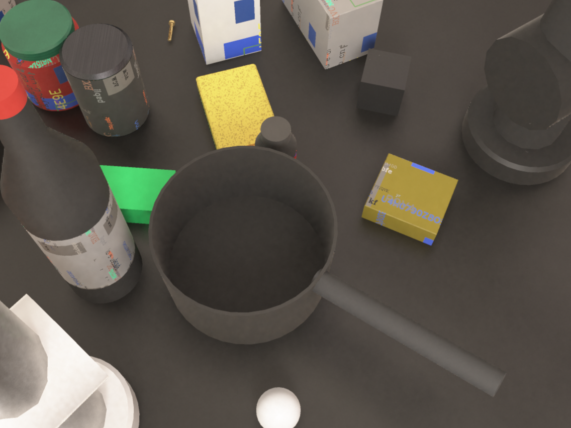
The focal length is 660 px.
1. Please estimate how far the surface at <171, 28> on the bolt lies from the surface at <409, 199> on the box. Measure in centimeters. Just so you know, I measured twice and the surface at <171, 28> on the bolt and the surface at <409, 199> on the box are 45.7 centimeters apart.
Straight line: 45.7 centimeters.
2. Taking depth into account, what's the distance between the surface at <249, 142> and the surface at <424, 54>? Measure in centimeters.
It comes to 31.8 centimeters.
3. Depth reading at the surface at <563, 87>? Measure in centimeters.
72.7 centimeters.
